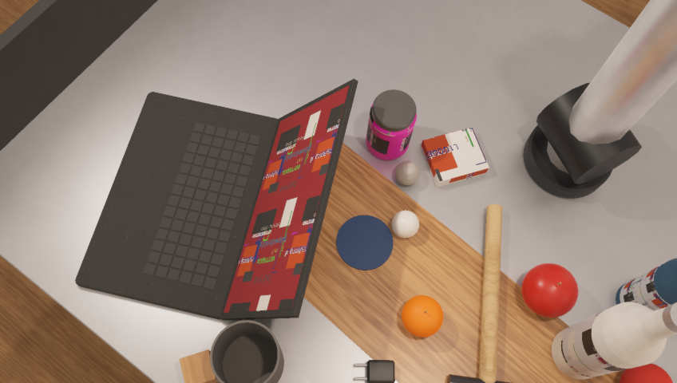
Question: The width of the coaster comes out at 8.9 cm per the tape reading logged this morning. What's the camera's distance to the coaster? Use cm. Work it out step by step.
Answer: Actual size ~ 8.9 cm (given)
Edges: (339, 230), (390, 255)
Size in pixels = sqrt((390 - 339)**2 + (255 - 230)**2) = 57 px
Focal length ~ 640 px
Depth = focal length * actual size / size in pixels = 640 * 8.9 / 57 = 99.9 cm
